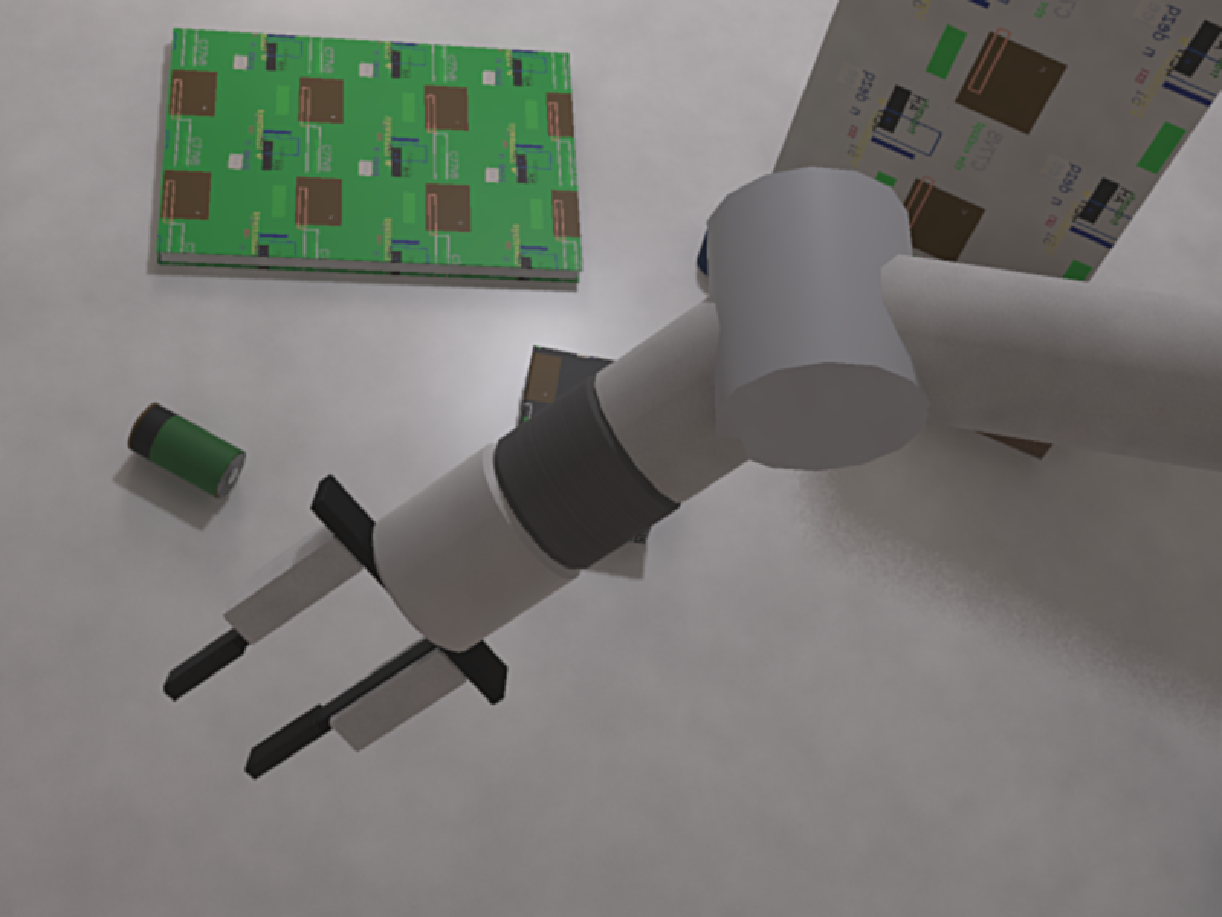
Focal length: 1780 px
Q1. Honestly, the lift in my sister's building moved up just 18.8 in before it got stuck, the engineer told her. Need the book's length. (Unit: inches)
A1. 8.7 in

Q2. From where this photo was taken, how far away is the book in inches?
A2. 37.8 in

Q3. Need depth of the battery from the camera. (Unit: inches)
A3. 33.2 in

